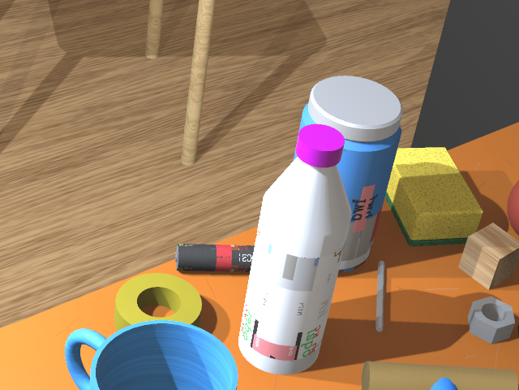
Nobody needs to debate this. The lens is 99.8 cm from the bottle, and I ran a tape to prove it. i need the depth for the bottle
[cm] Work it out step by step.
Distance = 99.8 cm (from the question)
Answer: 99.8 cm
